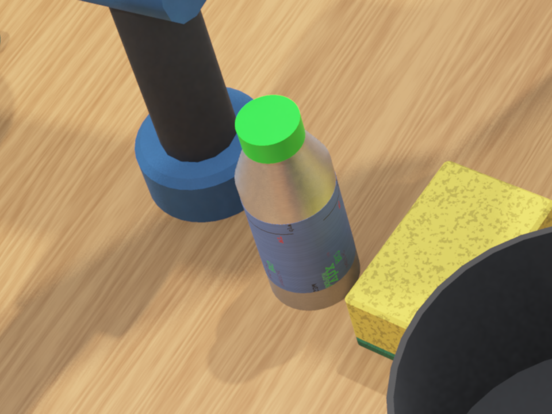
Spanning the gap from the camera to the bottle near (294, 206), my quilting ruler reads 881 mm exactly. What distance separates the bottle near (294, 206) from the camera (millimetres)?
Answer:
881 millimetres.
